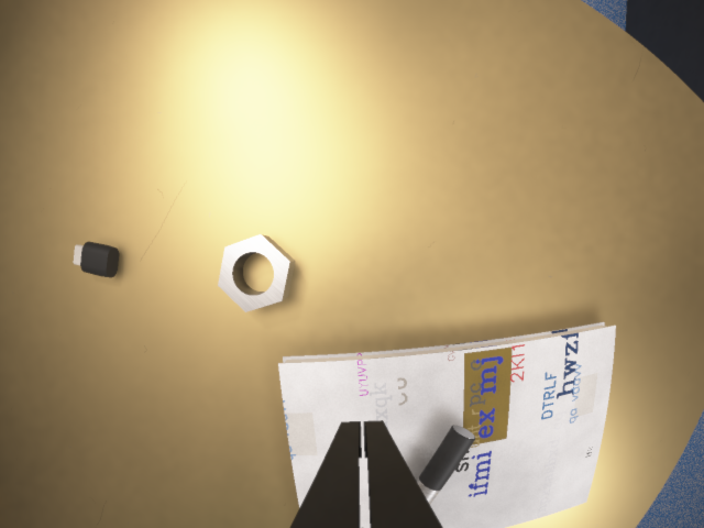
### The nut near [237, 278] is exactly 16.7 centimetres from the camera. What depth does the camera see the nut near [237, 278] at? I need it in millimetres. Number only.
167

